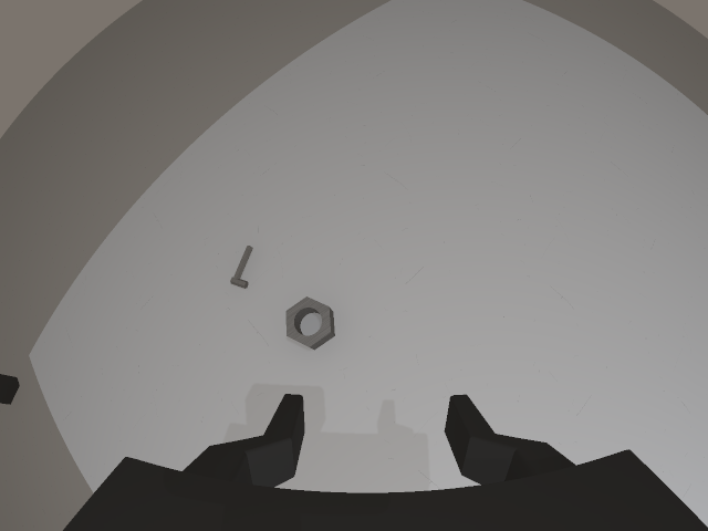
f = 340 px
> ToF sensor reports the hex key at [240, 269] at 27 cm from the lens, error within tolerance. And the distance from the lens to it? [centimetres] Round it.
27 cm
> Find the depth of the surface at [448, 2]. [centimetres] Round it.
40 cm
